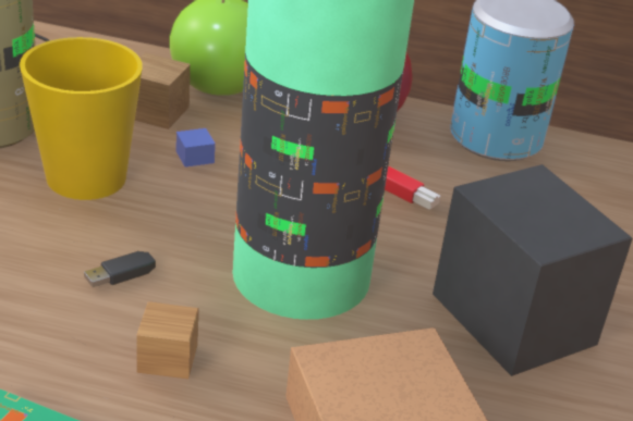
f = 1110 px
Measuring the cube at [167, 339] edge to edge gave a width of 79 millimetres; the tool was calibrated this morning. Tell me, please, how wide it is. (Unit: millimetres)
79

